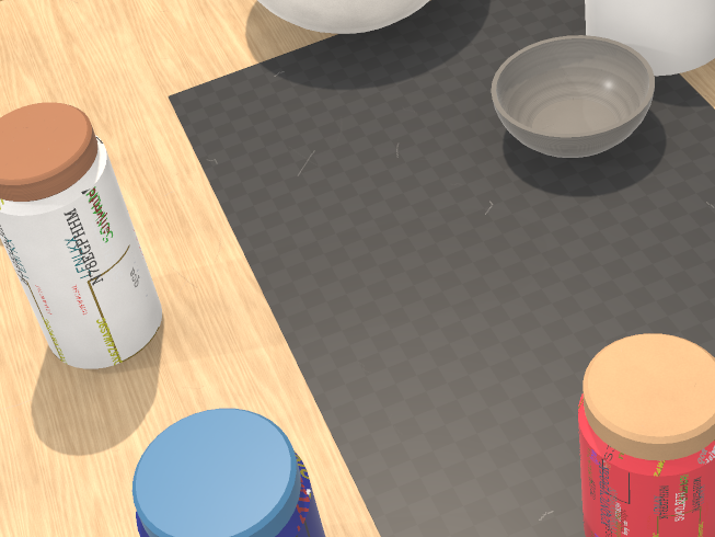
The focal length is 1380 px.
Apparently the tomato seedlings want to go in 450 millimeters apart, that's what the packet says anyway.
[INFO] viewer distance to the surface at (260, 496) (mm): 560
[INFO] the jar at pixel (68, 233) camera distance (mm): 679
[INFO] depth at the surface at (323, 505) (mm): 677
